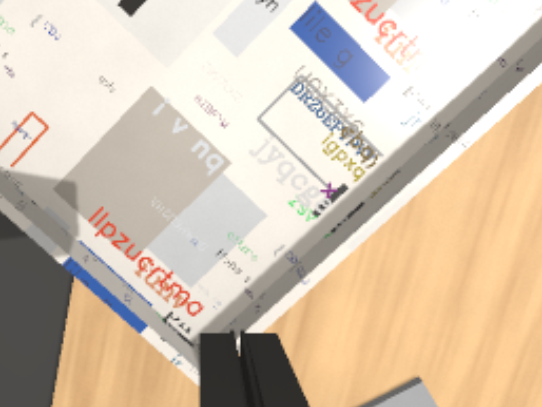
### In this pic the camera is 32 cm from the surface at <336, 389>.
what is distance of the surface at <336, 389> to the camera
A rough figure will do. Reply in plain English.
It's 32 cm away.

